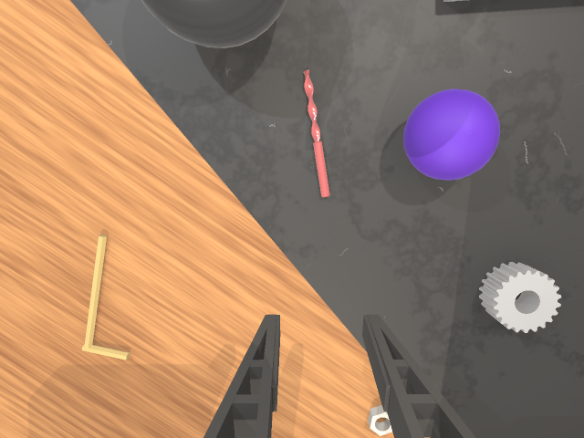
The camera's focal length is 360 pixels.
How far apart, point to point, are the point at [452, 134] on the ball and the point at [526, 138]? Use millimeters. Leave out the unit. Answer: 65
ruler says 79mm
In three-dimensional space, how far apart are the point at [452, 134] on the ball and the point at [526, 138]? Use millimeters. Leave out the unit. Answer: 79
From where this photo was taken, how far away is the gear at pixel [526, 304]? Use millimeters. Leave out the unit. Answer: 225
